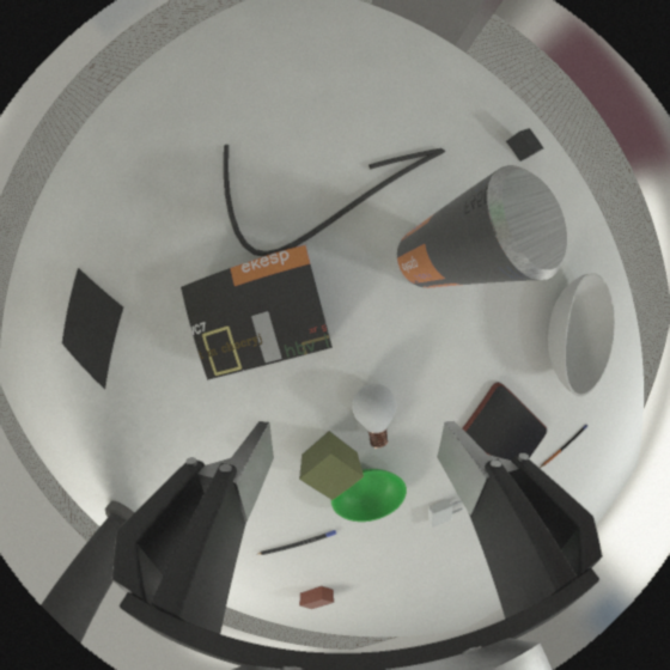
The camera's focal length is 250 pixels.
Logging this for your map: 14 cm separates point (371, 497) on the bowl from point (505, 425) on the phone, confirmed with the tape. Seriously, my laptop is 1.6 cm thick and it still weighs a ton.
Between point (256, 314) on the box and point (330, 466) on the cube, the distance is 10.8 cm.
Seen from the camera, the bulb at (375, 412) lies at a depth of 14.7 cm.
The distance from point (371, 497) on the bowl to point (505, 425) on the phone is 14 cm.
